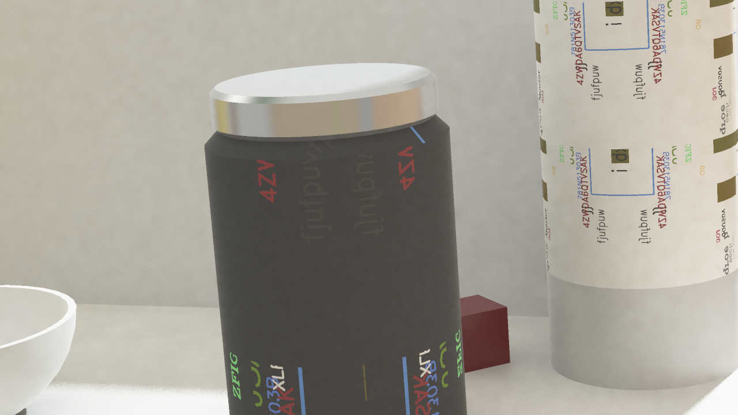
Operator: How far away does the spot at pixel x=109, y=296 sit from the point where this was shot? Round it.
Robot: 79 cm
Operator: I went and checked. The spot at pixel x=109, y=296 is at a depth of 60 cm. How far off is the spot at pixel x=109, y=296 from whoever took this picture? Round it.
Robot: 60 cm
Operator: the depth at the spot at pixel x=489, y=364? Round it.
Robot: 50 cm
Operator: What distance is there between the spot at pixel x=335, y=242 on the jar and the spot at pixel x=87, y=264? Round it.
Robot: 22 cm
